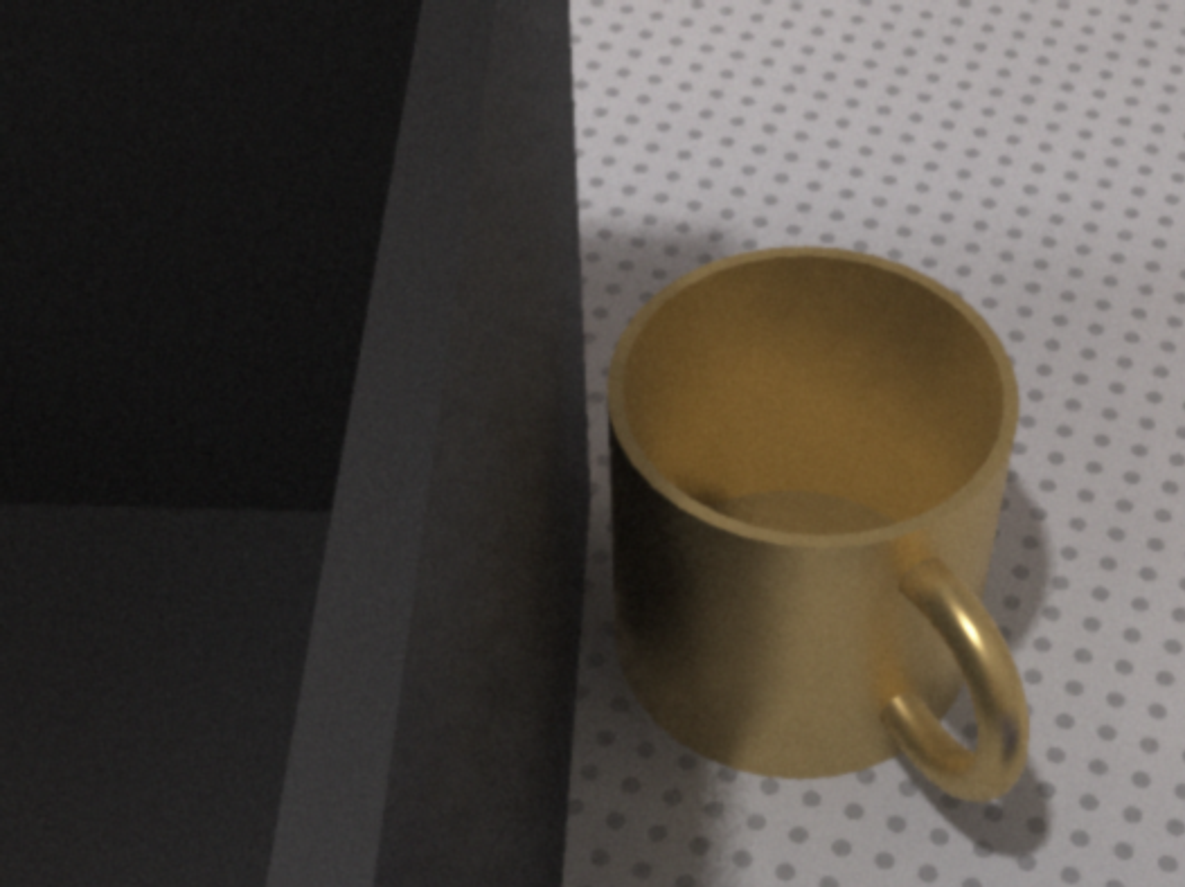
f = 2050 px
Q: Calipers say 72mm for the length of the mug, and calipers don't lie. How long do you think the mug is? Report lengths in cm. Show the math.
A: Real size ~ 7.2 cm, as given
So the length is 7.2 cm.
